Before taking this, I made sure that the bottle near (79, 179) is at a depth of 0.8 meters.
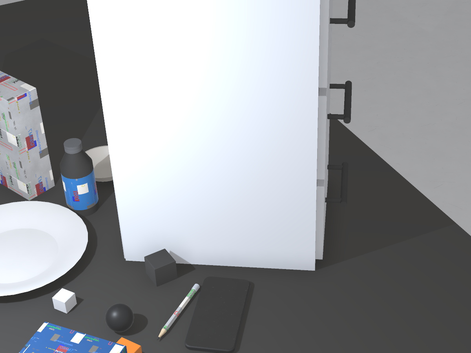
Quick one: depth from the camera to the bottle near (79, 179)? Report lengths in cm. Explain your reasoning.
Distance ≈ 80.0 cm (as stated)
So the depth is 80.0 cm.
